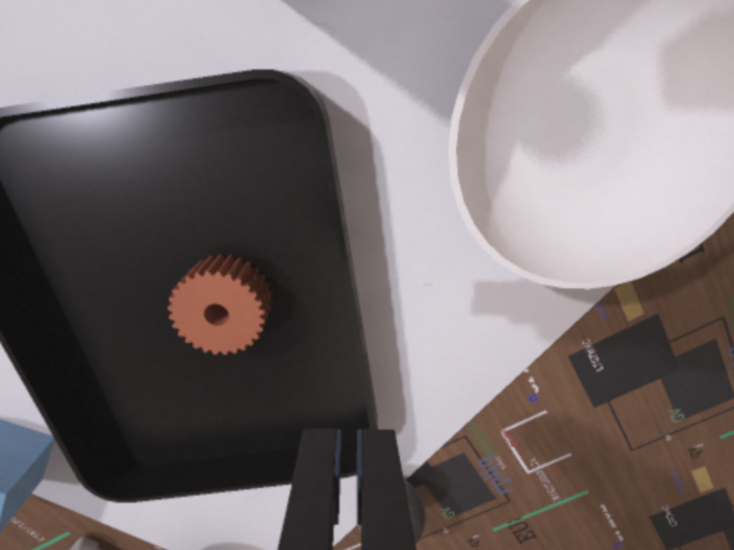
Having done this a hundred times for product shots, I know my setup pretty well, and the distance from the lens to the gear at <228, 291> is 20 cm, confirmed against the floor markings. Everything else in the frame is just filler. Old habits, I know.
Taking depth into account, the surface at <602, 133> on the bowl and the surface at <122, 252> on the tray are 23 cm apart.
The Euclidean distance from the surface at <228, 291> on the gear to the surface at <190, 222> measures 4 cm.
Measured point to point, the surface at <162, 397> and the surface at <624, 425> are 28 cm apart.
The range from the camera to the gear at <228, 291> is 20 cm.
